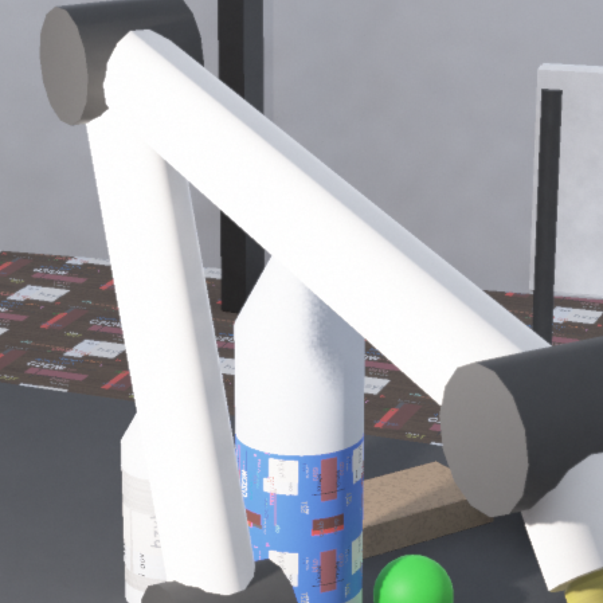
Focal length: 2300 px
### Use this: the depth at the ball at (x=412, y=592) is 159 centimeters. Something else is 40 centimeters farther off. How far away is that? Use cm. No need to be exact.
199

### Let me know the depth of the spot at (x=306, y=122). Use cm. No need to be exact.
487

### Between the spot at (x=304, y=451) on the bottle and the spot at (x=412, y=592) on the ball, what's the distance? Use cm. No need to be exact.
14

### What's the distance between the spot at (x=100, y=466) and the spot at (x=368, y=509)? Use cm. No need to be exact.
27

